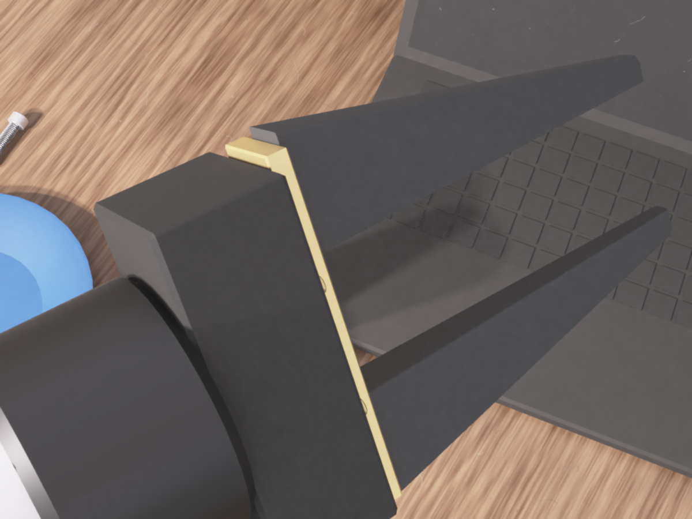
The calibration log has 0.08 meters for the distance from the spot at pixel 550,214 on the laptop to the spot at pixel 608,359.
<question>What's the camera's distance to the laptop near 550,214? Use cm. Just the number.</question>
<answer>54.2</answer>
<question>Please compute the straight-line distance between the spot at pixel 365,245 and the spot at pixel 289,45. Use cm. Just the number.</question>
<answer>13.4</answer>
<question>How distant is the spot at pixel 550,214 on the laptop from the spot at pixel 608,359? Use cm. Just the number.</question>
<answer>8</answer>
